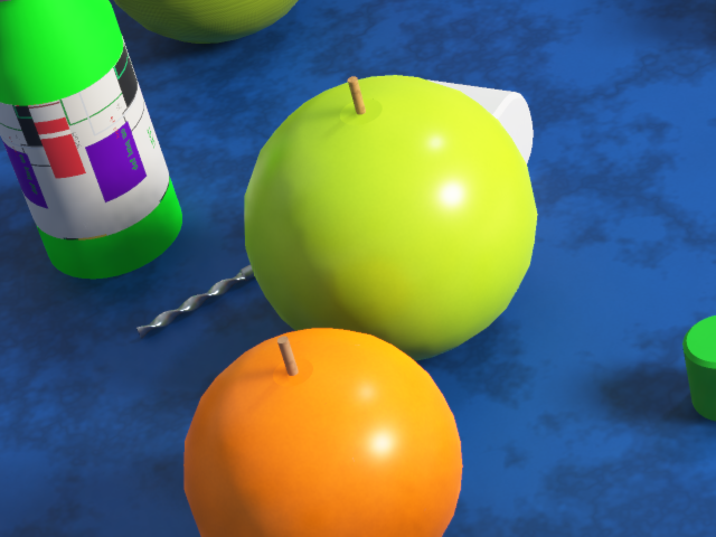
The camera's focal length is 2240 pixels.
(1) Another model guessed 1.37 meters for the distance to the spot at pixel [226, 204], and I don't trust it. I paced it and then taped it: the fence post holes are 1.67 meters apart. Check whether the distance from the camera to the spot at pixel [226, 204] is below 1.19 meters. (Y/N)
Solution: Y.
